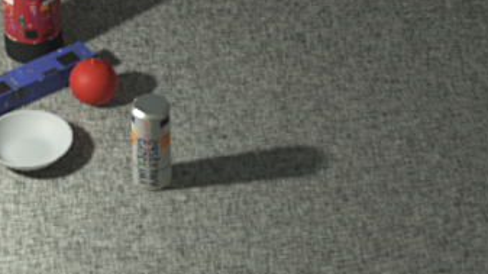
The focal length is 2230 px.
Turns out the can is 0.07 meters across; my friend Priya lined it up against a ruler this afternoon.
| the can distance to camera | 4.12 meters |
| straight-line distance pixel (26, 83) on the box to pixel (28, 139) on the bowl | 0.13 meters |
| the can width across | 0.07 meters |
